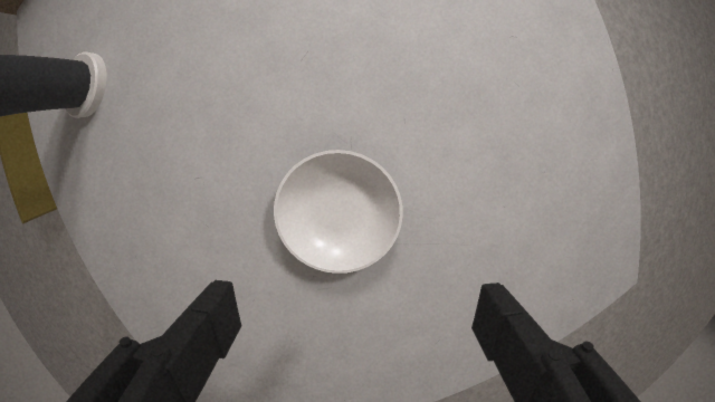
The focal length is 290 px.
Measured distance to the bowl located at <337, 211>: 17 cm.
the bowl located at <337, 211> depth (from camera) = 17 cm
